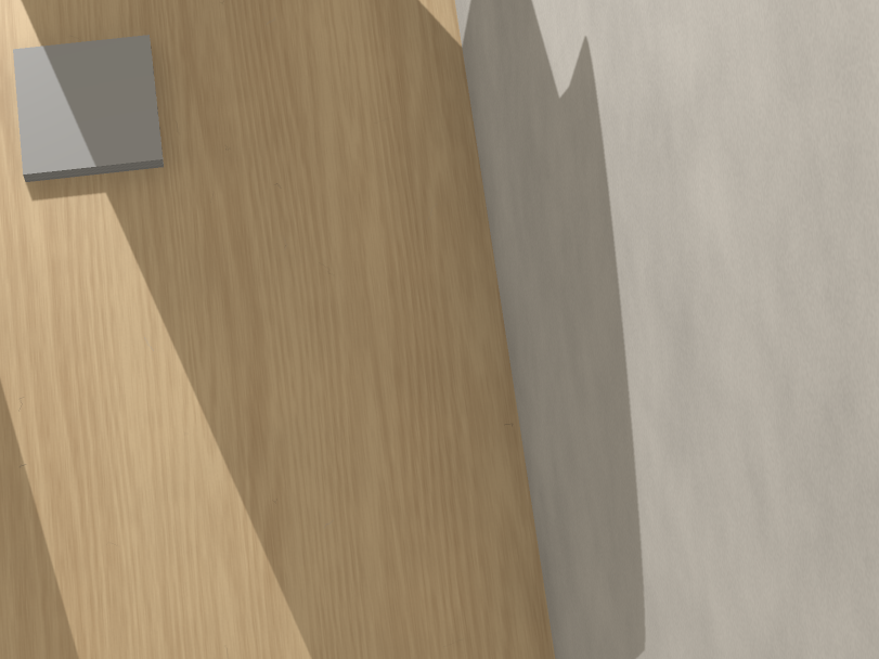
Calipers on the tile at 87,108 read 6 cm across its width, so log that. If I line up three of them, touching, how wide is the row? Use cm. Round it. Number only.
18
